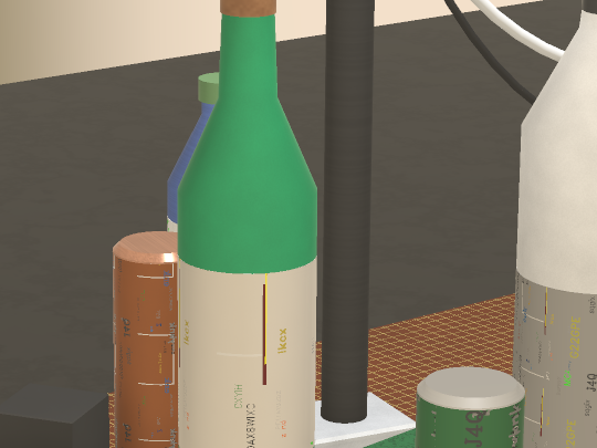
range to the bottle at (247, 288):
1.4 m
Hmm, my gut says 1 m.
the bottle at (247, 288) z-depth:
1.4 m
